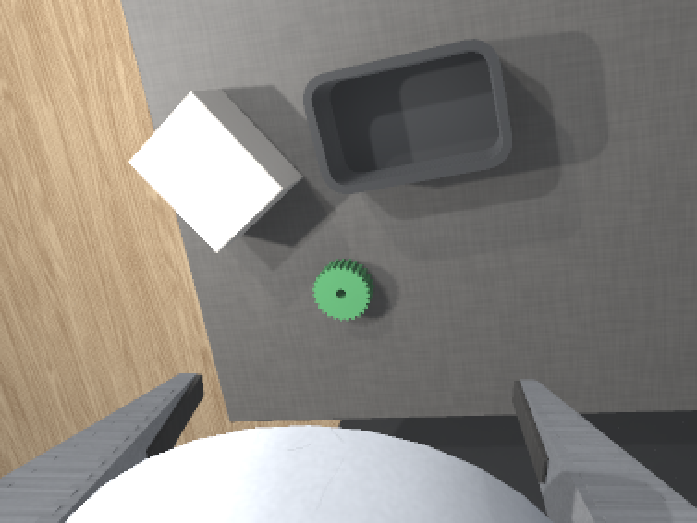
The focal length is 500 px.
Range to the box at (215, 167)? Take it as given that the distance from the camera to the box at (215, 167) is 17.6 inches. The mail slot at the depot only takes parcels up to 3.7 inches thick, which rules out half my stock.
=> 17.6 inches
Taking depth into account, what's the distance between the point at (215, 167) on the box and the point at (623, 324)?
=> around 16.1 inches
